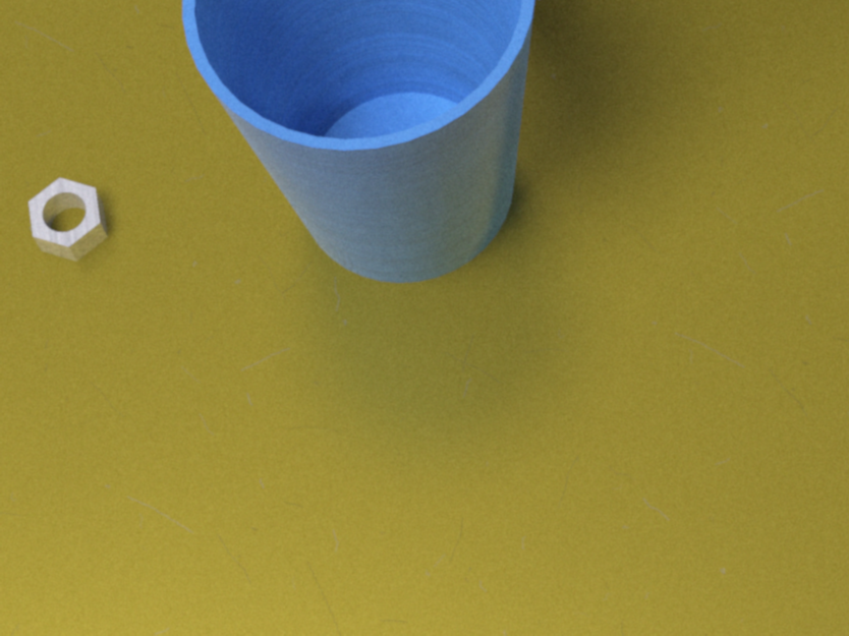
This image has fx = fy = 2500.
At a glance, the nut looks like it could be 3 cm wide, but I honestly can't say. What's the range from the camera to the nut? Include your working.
Physical span ≈ 2.1 cm
Edge pixels: (38, 242), (98, 195)
Span in the image = √((98 - 38)² + (242 - 195)²) = 76 px
Distance = focal length × physical span / span in the image = 2500 × 2.1 / 76 = 69.1 cm
